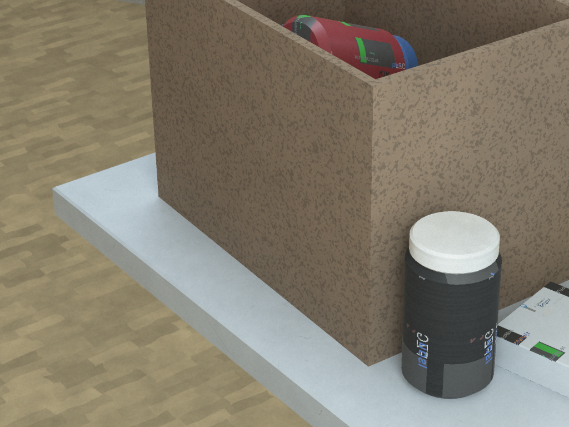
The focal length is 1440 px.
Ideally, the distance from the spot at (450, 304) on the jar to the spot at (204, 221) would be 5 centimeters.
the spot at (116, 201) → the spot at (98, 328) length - 147 centimeters
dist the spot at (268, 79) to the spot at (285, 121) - 3 centimeters
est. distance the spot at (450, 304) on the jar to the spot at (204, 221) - 30 centimeters
